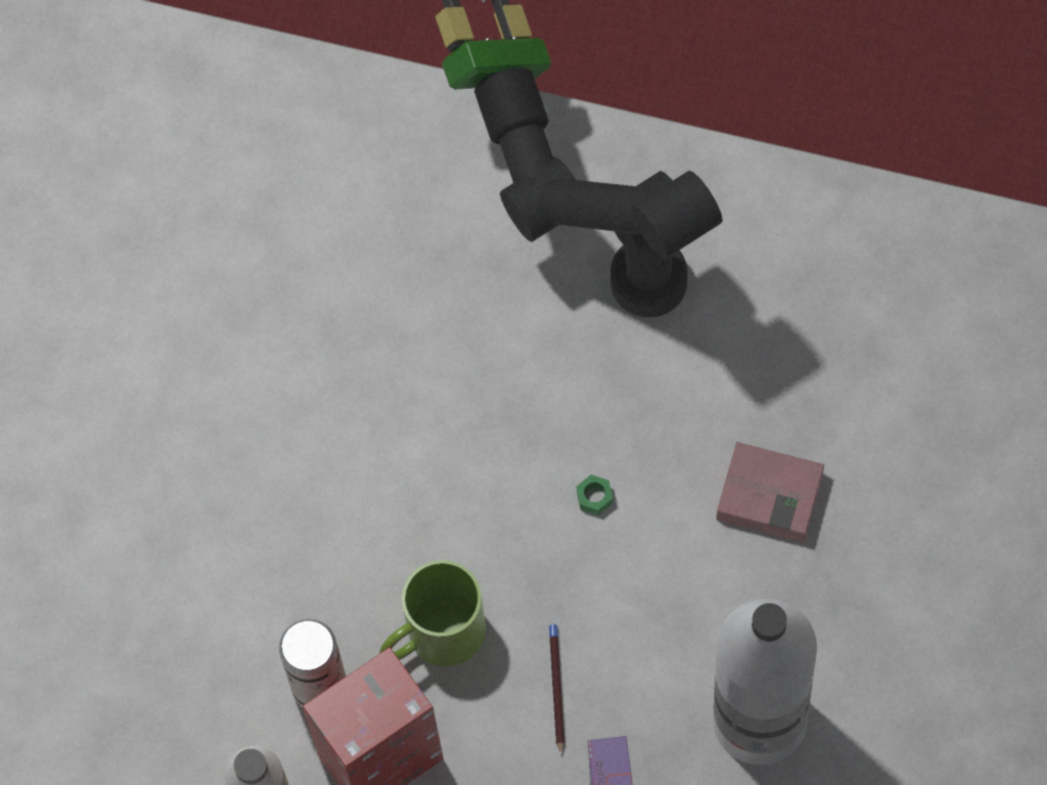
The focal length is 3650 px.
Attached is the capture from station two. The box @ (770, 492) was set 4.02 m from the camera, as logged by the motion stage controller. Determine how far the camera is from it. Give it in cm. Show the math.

Depth ≈ 402.0 cm (as stated)
No estimate is needed, so the answer is 402.0 cm.
